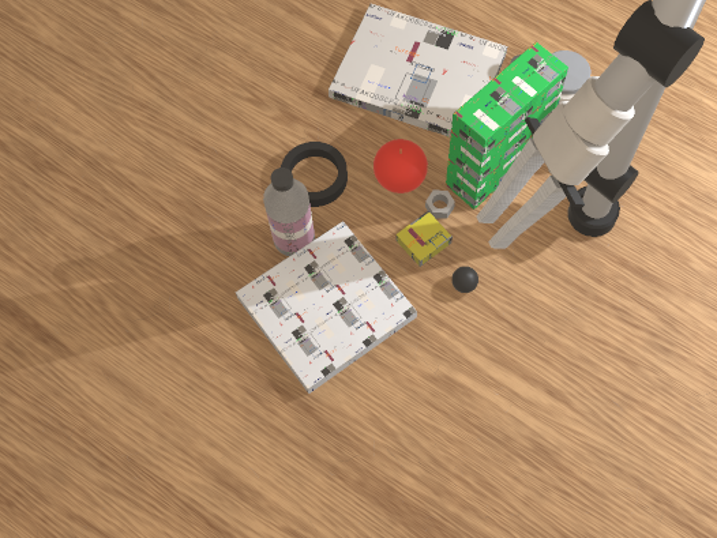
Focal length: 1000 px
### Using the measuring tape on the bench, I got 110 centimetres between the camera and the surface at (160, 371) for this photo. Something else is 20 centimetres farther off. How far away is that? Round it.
130 centimetres

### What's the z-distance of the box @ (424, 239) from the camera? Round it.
113 centimetres

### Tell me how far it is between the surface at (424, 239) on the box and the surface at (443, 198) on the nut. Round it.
6 centimetres

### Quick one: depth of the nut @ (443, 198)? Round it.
117 centimetres

